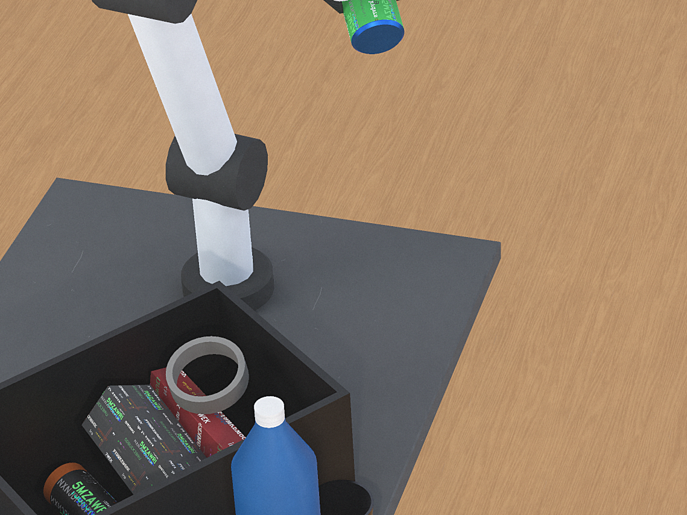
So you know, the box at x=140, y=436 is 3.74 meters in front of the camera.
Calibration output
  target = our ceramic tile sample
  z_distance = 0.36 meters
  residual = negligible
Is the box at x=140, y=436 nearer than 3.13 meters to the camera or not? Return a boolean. False
